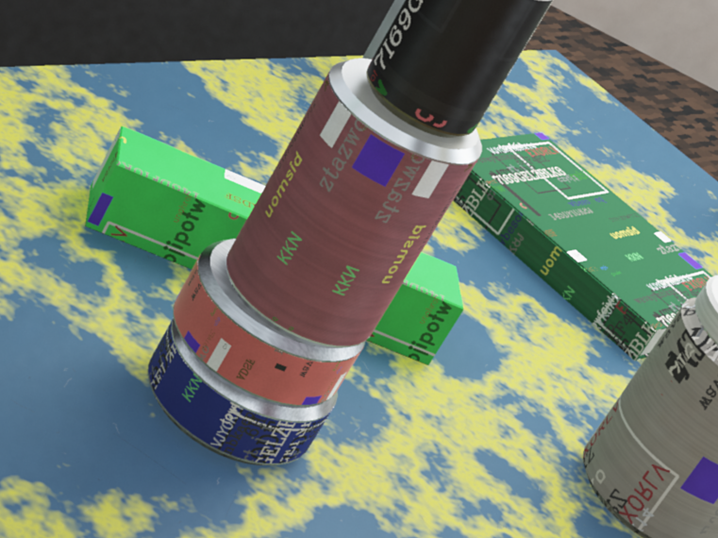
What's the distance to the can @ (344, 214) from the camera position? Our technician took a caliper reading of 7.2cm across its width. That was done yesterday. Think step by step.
Physical size = 7.2 cm (as stated)
Edges: (276, 166), (420, 253)
Size in the image = sqrt((420 - 276)^2 + (253 - 166)^2) = 168 px
Focal length ≈ 1920 px
Distance = focal length * physical size / size in the image = 1920 * 7.2 / 168 = 82.3 cm
